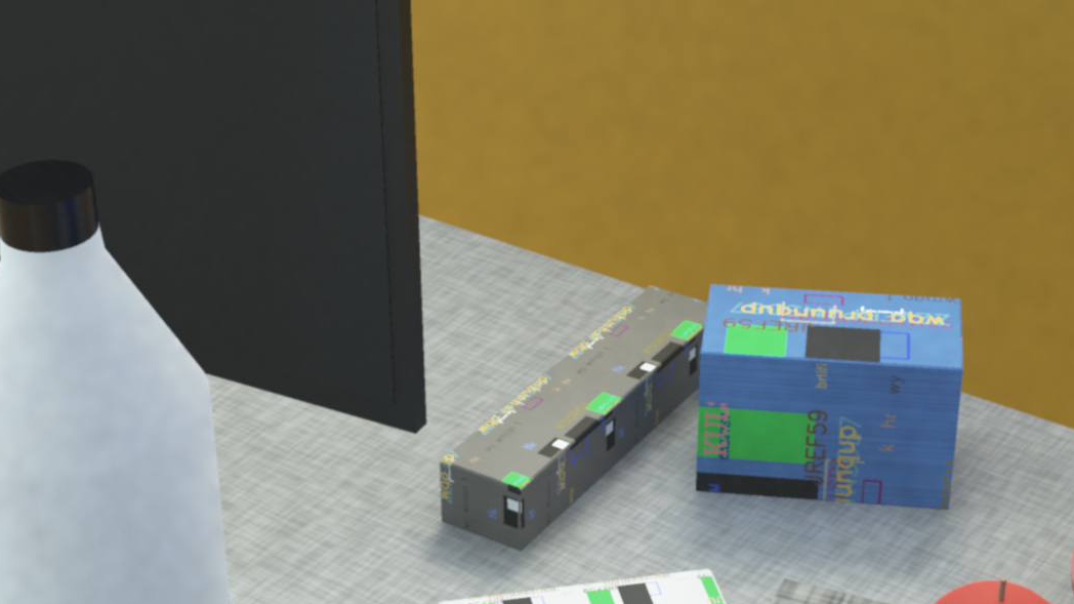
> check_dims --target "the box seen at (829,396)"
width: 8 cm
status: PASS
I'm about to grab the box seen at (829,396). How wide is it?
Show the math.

True size ≈ 8.0 cm (as stated)
No estimate is needed, so the answer is 8.0 cm.
